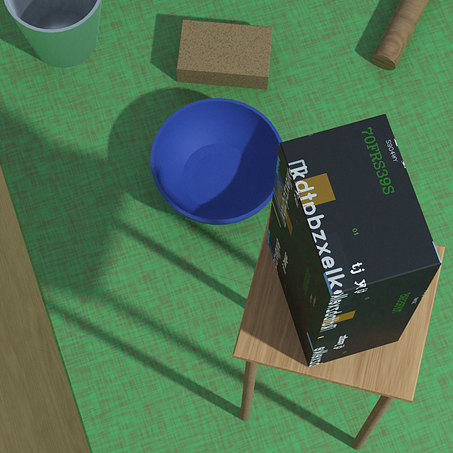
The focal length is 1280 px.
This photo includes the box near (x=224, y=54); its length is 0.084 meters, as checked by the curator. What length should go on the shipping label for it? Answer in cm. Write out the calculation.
Actual size ≈ 8.4 cm (your figure)
No estimate is needed, so the answer is 8.4 cm.
